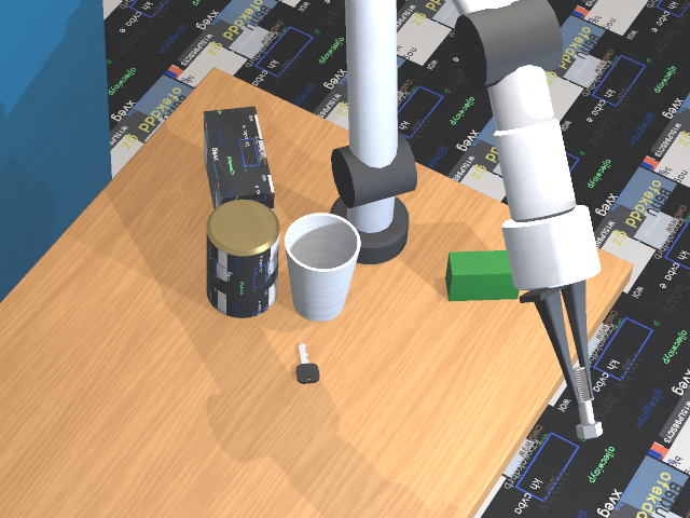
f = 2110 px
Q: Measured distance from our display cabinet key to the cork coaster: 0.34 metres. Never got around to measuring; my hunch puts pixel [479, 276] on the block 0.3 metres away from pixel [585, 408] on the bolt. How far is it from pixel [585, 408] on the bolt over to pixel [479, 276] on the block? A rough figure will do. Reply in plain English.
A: Approximately 0.4 metres.
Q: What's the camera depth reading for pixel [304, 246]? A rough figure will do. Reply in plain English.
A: About 2.2 metres from the camera.
